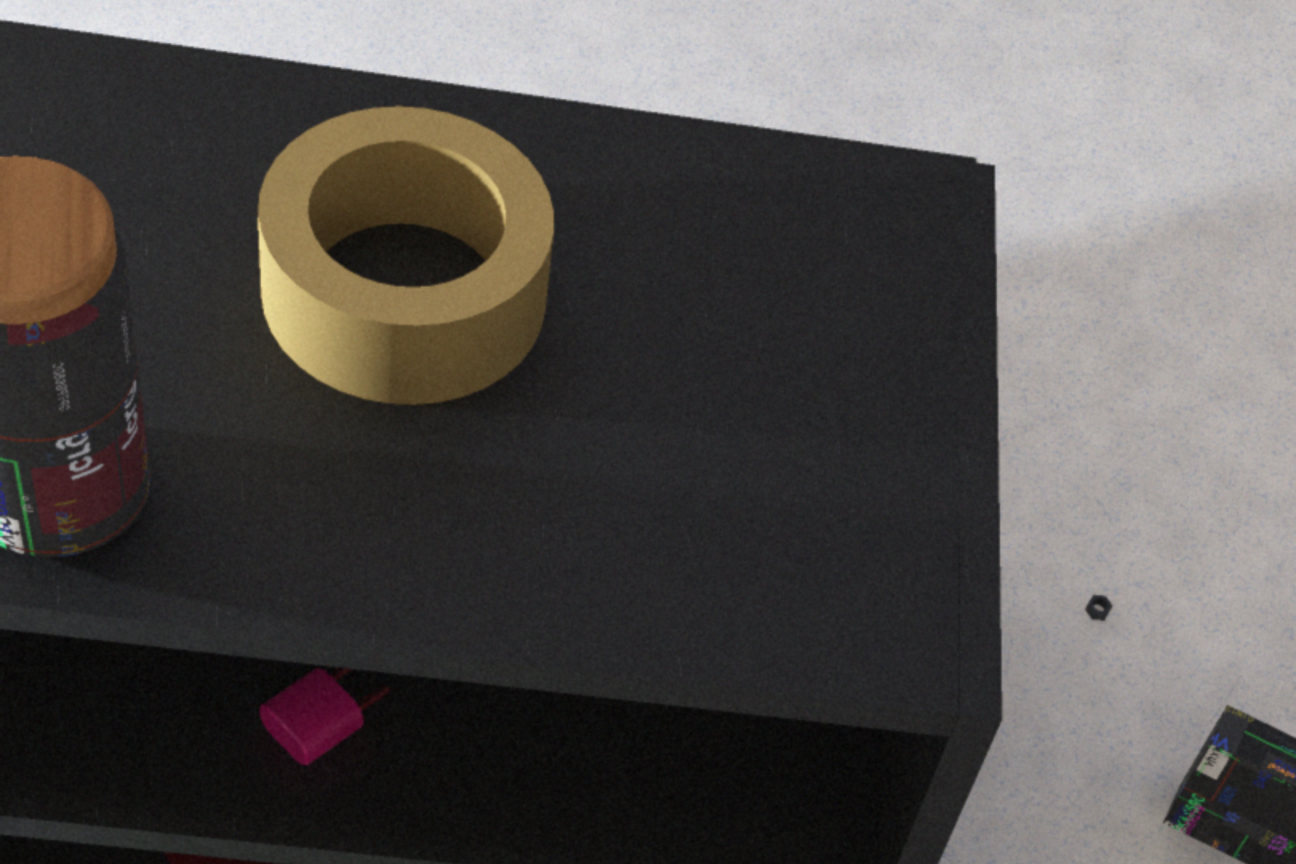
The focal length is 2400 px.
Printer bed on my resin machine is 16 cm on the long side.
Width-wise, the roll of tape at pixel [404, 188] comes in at 11 cm.
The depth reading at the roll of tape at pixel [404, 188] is 97 cm.
